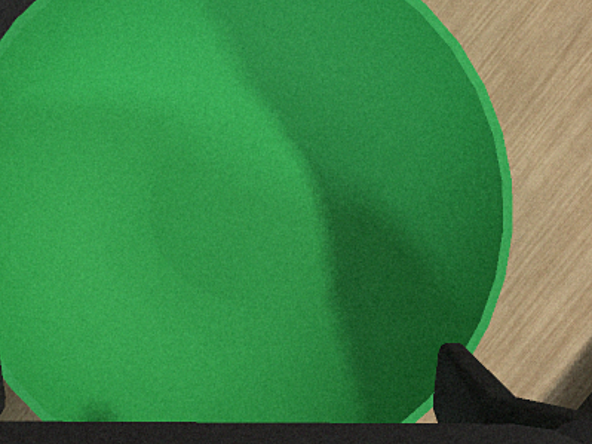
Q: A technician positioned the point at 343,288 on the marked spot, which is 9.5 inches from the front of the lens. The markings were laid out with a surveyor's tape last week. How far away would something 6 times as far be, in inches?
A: 57 inches
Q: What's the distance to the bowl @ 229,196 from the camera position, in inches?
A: roughly 9.5 inches
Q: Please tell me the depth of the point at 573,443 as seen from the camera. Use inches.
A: roughly 2.8 inches
